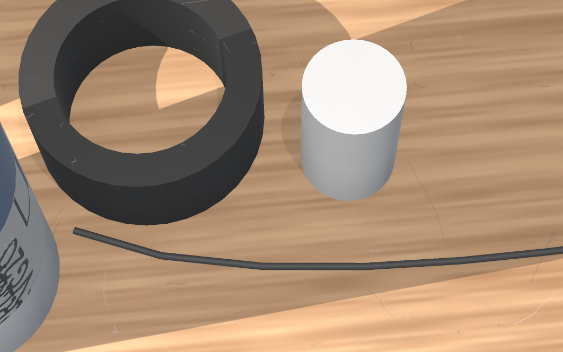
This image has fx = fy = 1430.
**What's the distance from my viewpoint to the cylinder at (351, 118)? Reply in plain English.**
It's about 585 millimetres away.

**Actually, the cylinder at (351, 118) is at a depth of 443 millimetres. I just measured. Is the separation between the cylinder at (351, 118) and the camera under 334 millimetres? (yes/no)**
No.

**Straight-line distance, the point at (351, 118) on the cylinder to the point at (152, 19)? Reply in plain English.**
It comes to 94 millimetres.

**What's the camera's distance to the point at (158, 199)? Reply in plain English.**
It's 470 millimetres away.

